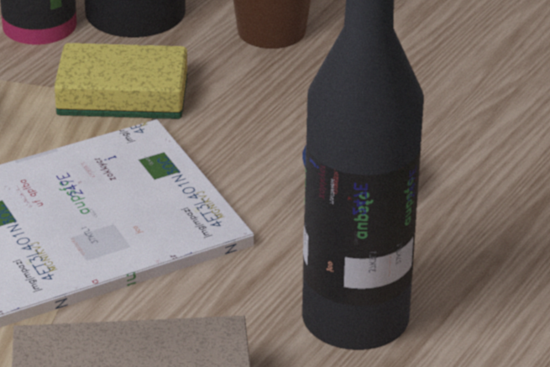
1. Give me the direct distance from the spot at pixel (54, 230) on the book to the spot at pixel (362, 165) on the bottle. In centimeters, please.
29 cm
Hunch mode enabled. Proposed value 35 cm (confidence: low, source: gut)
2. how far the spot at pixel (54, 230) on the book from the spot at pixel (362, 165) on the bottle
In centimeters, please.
29 cm
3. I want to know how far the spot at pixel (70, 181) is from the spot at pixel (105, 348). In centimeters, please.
23 cm
